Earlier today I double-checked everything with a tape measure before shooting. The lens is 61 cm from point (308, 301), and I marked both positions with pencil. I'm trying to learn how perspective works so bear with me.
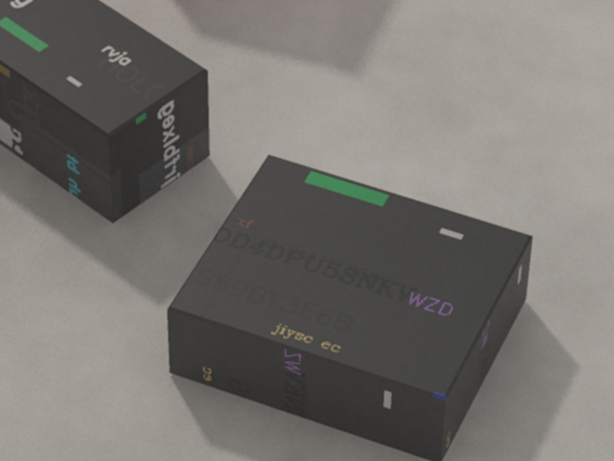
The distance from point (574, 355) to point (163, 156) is 12 cm.
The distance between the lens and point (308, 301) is 61 cm.
